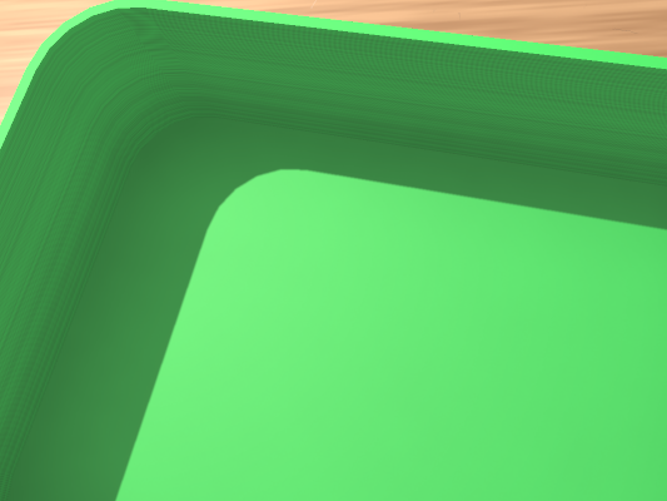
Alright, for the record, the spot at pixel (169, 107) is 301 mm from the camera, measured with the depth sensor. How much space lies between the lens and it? 301 mm
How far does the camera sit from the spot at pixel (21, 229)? 252 mm
